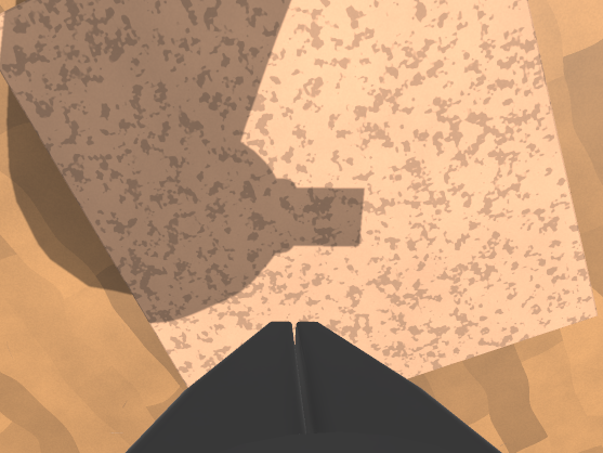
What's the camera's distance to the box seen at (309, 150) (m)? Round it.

0.2 meters

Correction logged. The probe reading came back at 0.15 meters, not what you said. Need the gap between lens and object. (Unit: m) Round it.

0.15 meters

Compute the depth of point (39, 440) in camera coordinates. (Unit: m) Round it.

0.21 meters

